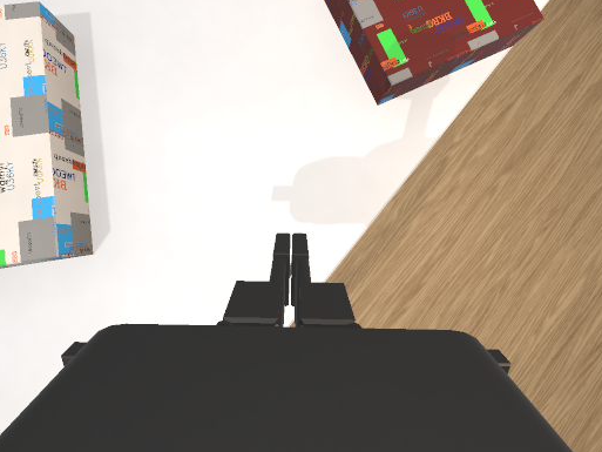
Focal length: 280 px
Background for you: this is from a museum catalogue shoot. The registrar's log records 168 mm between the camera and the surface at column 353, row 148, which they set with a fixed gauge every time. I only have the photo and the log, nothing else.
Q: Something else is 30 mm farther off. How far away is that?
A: 198 mm.
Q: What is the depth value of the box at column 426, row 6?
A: 150 mm.
